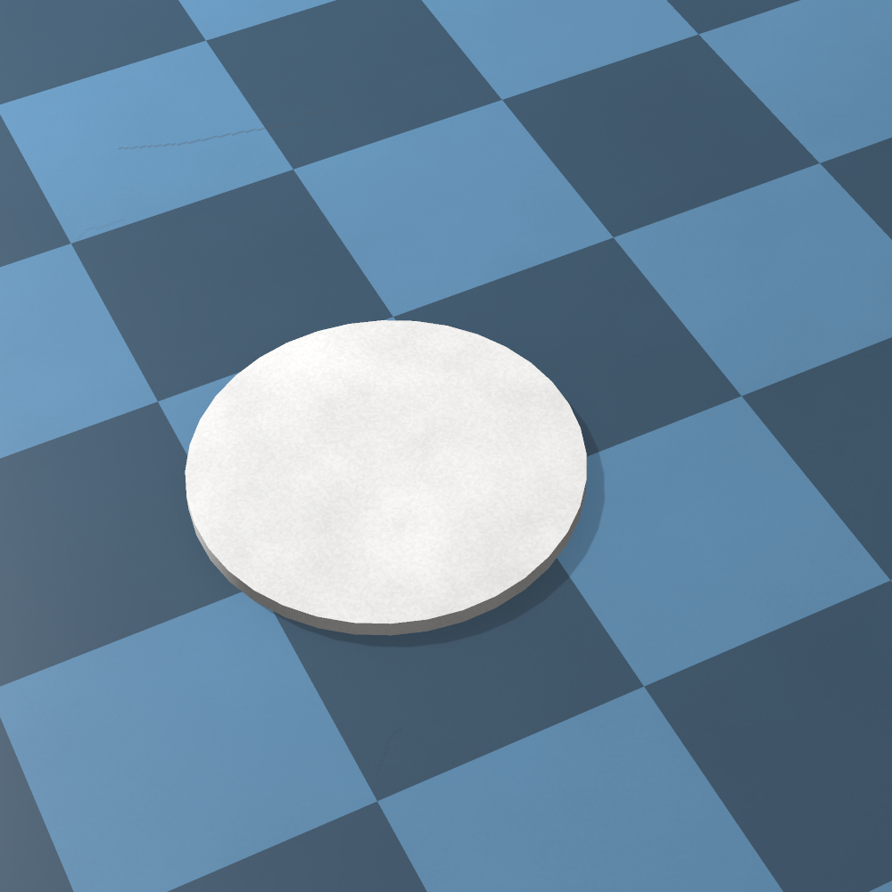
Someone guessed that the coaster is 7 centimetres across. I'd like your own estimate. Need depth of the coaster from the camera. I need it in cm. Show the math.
Real size ≈ 8.7 cm
Edges: (185, 477), (585, 477)
Size in the image = 585 − 185 = 400 px
Focal length ≈ 2090 px
Distance = focal length × real size / size in the image = 2090 × 8.7 / 400 = 45.5 cm
